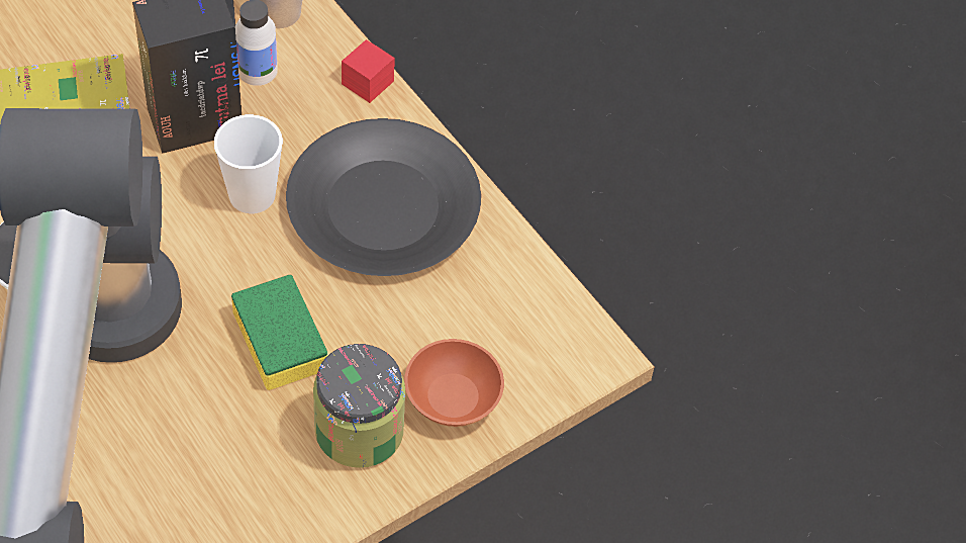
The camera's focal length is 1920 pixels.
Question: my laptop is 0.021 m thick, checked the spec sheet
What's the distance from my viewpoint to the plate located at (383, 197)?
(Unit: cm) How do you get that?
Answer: Actual size ~ 20.0 cm
Edges: (286, 197), (480, 197)
Apparent size = 480 - 286 = 194 px
Distance from the camera = focal length * actual size / apparent size = 1920 * 20.0 / 194 = 197.9 cm
